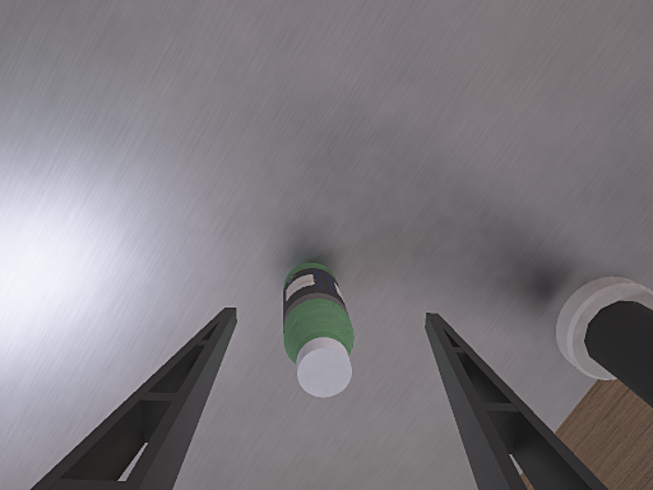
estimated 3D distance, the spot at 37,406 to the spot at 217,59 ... 31.7 centimeters.
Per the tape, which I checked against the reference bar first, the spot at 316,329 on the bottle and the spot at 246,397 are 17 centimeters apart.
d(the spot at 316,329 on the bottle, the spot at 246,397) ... 17 centimeters.
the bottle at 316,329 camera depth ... 28 centimeters.
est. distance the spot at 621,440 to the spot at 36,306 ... 159.1 centimeters.
